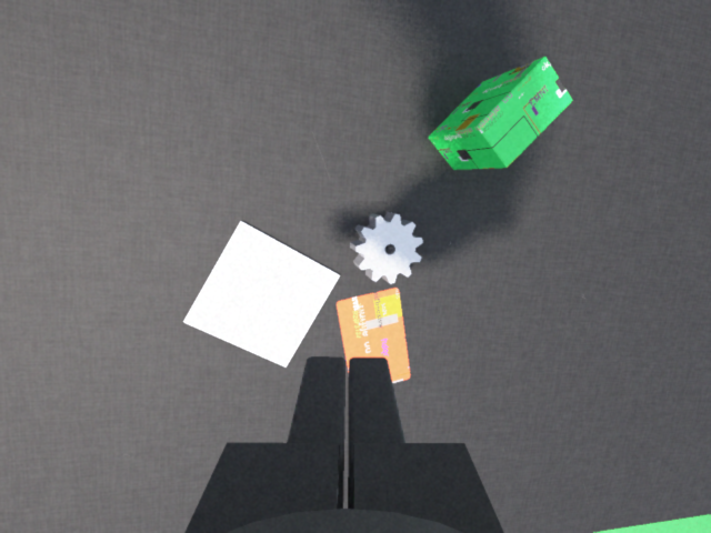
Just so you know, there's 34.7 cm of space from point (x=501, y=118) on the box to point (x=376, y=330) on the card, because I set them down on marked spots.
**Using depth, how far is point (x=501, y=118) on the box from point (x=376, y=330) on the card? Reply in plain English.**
According to the information above, 34.7 cm.

